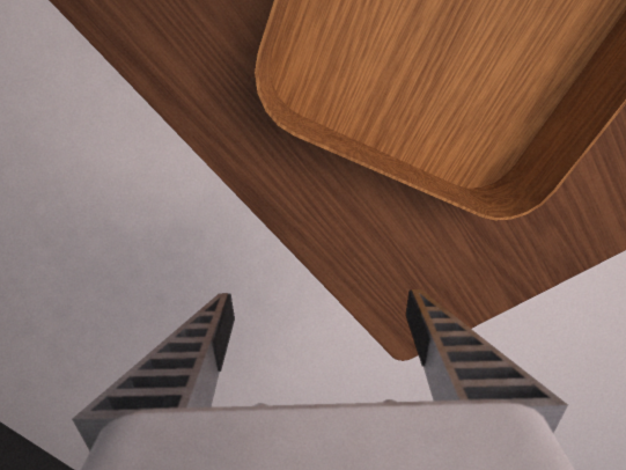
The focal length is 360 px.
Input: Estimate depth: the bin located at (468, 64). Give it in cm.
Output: 27
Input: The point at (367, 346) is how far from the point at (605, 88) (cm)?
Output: 32.1
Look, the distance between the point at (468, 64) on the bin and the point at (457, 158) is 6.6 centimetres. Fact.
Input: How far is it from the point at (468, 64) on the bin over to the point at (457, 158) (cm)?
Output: 6.6
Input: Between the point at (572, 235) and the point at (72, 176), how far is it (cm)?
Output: 42.2
